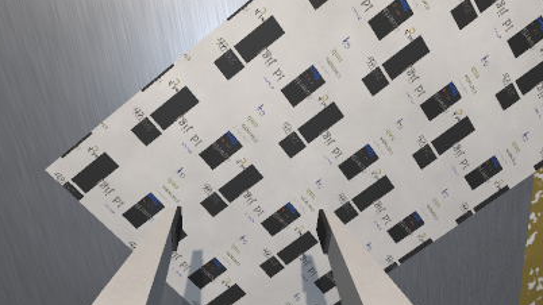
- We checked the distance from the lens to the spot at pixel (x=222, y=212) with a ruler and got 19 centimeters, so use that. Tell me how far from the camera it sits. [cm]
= 19
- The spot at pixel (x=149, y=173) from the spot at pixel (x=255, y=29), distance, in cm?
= 9
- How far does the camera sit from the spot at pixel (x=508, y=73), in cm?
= 19
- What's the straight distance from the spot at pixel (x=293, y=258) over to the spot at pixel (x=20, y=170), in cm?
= 16
